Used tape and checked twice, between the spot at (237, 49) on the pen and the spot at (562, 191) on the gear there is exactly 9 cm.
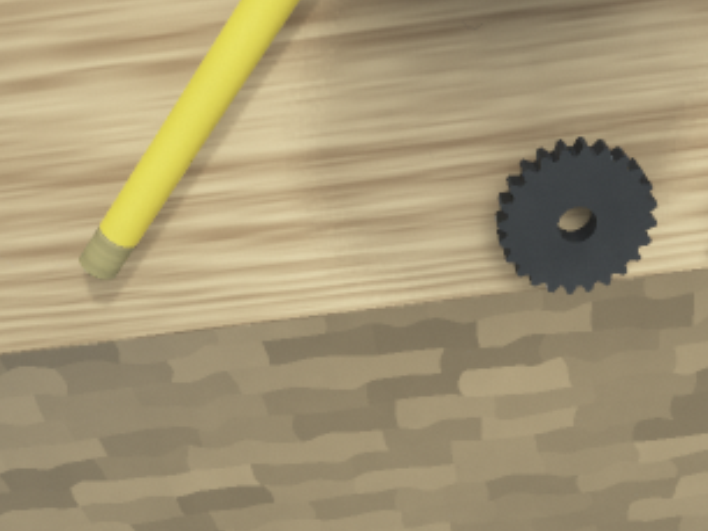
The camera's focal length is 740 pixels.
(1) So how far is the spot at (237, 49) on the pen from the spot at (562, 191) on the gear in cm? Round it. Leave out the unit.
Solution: 9
